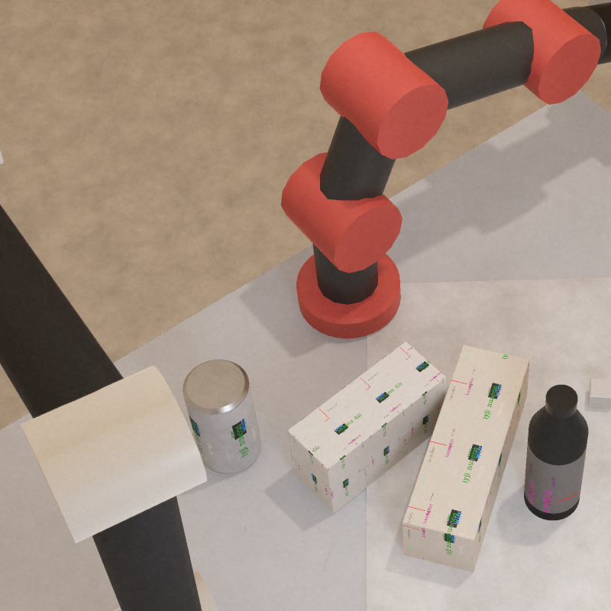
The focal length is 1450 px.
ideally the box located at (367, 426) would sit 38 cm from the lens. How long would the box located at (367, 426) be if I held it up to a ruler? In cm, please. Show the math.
Distance from the camera ≈ 148.8 cm
Edge pixels: (300, 480), (438, 370)
Size in pixels = √((438 − 300)² + (480 − 370)²) = 176 px
Physical size = distance from the camera × size in pixels ÷ focal length = 148.8 × 176 ÷ 1450 = 18.1 cm
